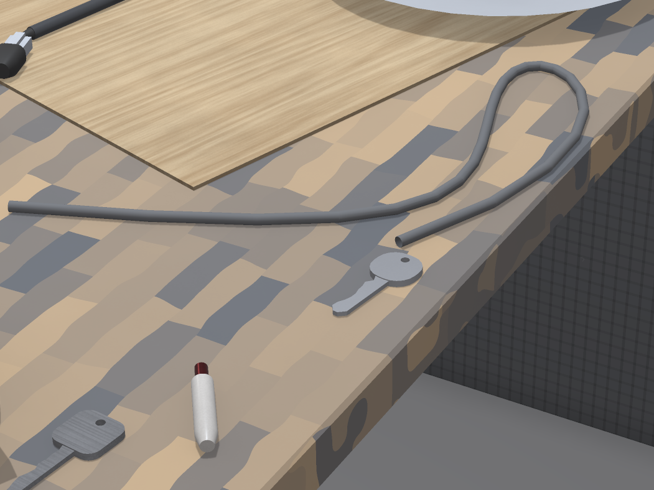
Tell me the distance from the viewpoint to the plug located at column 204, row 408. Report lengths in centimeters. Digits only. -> 73.9
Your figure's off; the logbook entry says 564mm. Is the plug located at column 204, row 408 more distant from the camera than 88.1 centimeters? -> Nope.
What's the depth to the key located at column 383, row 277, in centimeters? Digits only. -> 63.1
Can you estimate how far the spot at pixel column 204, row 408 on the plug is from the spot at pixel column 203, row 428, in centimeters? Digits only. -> 0.9
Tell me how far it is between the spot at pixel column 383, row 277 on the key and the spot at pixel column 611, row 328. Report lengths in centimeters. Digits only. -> 71
